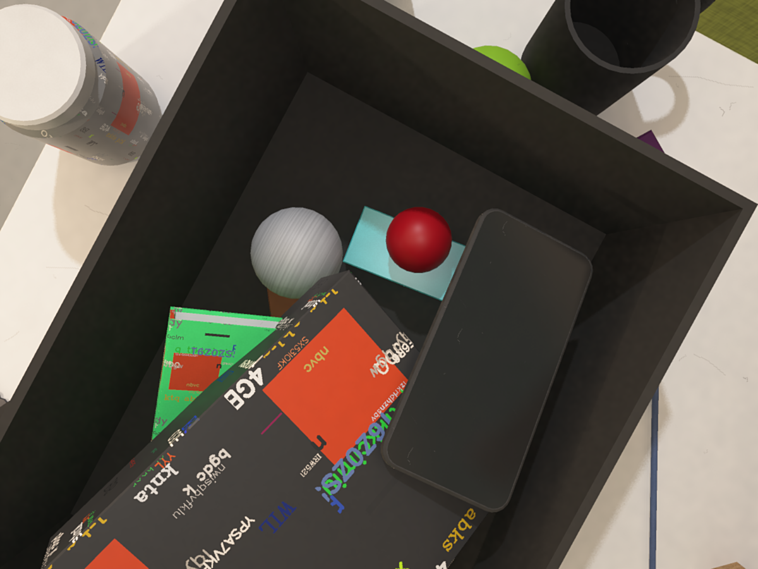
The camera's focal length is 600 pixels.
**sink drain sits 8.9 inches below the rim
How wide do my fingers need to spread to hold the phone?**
2.8 inches

